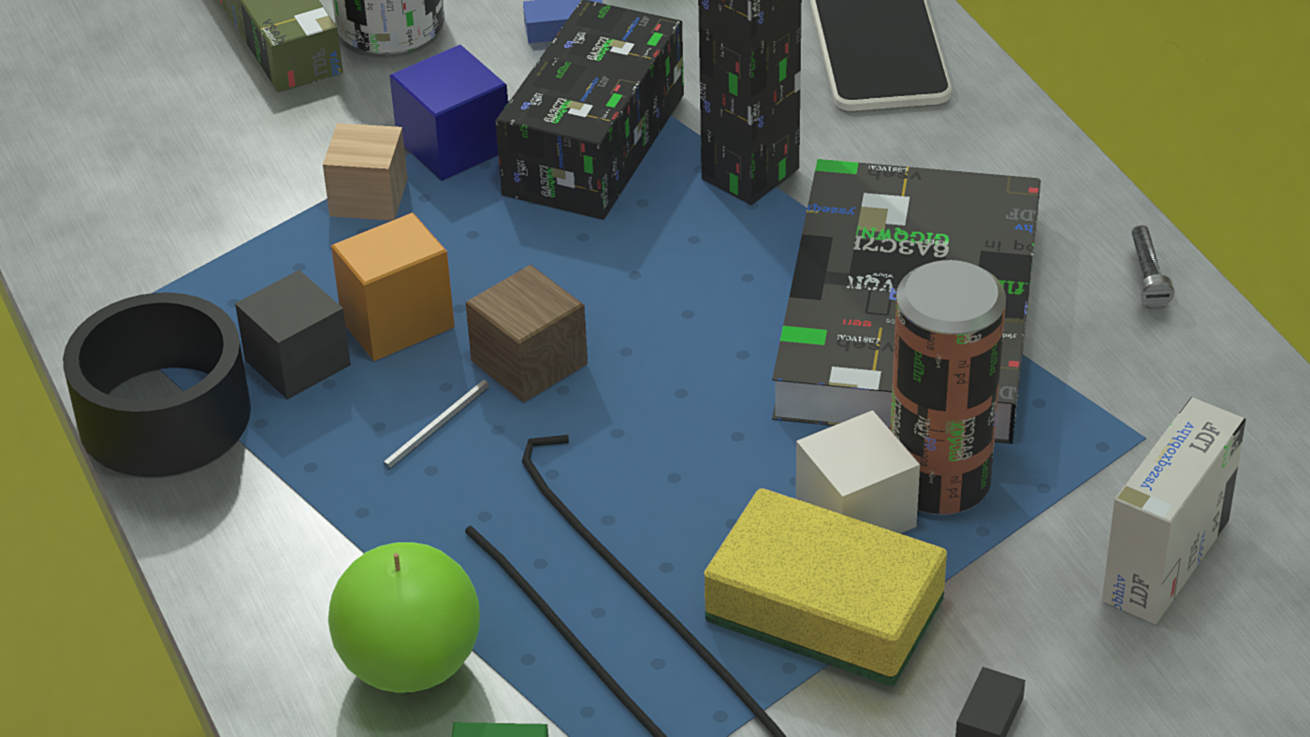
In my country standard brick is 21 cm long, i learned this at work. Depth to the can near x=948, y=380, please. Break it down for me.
Real span: about 5.2 cm
Endpoints: (893, 384), (997, 391)
Apparent span = sqrt((997 - 893)^2 + (391 - 384)^2) = 104 px
Focal length: about 2760 px
Depth = focal length * real span / apparent span = 2760 * 5.2 / 104 = 138.0 cm
